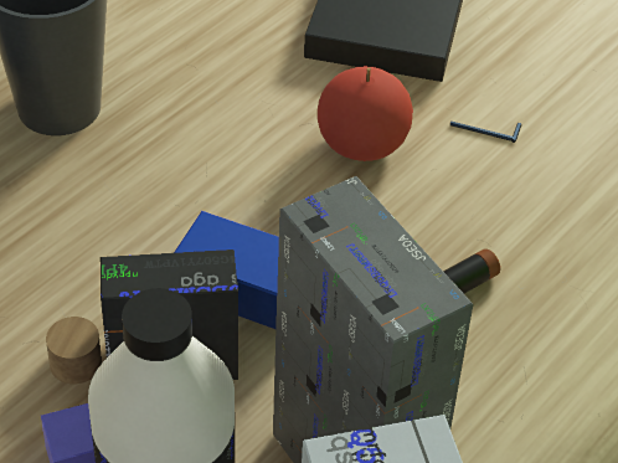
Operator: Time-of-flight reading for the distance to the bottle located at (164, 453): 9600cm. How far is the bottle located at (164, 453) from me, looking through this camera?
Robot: About 64.1cm, going by the photo. Is 9600cm a typo?
